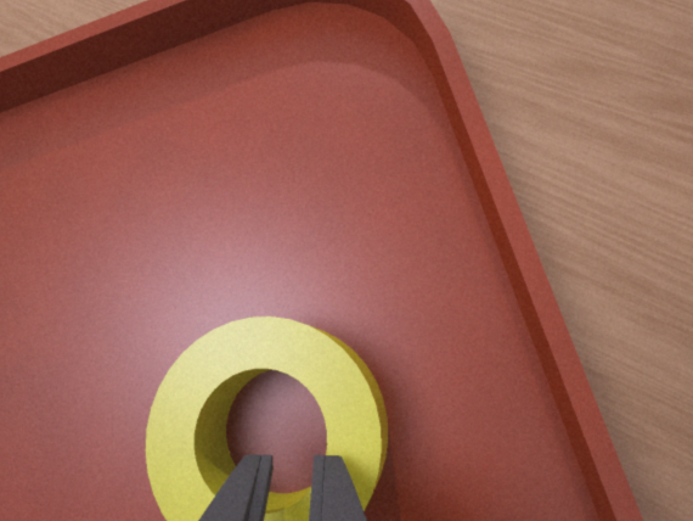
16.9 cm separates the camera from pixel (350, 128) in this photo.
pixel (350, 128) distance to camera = 16.9 cm
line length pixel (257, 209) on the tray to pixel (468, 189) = 7 cm
